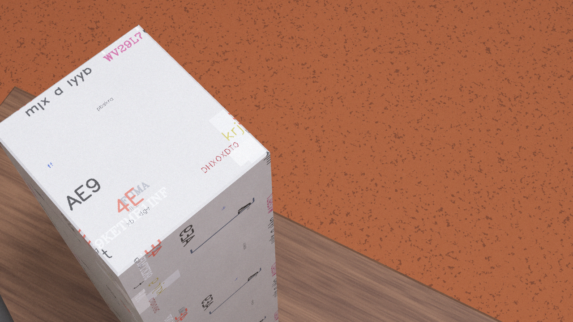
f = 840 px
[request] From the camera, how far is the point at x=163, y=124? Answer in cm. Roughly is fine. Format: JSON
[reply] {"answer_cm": 28}
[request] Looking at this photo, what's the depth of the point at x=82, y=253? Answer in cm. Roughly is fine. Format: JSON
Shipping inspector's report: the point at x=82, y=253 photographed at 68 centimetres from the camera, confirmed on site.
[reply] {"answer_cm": 68}
